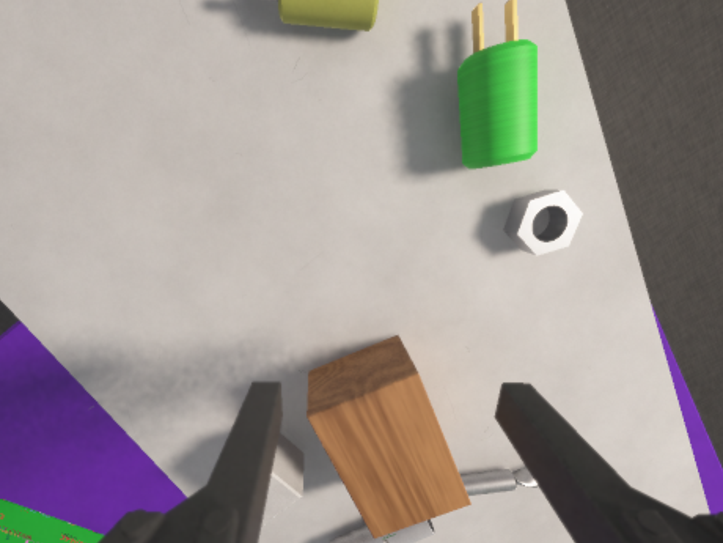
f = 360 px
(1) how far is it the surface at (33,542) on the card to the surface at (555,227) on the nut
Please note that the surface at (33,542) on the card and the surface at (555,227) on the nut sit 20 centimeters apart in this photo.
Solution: I get 20 centimeters.
